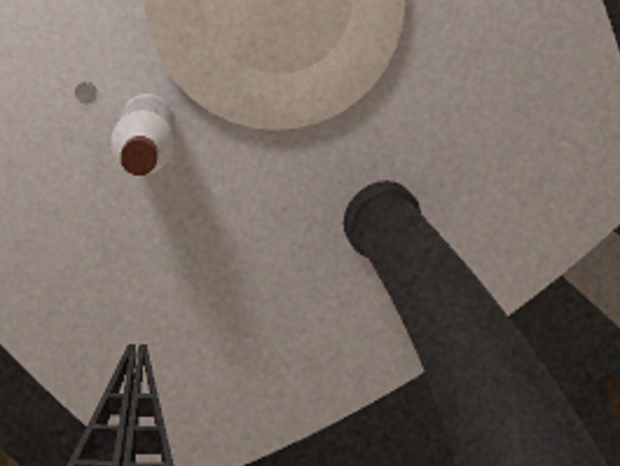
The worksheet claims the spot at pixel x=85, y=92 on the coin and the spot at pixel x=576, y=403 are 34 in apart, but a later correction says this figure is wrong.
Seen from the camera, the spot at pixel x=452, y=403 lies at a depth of 11.9 in.
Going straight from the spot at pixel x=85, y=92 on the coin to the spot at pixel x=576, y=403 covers 105.2 in.
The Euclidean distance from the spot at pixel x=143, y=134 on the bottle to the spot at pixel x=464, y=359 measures 11.5 in.
